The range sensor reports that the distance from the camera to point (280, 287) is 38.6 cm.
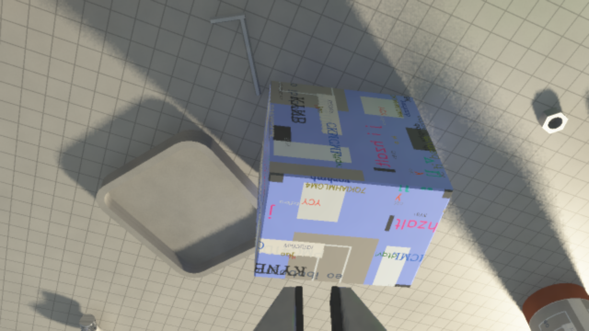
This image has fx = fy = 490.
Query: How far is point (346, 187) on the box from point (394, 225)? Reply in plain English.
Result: Straight line: 3.4 cm.
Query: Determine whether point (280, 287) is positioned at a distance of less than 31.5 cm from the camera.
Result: No.
